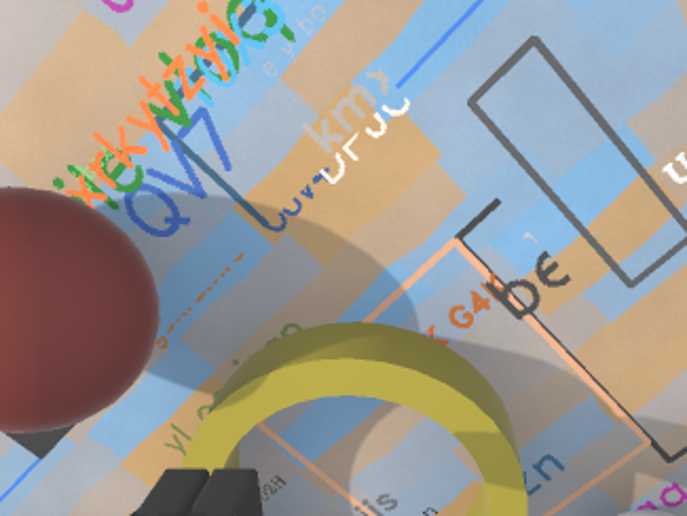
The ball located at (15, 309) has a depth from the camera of 14 cm.
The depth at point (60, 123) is 19 cm.
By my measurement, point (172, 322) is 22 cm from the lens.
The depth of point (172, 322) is 22 cm.
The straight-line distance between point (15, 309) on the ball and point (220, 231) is 6 cm.
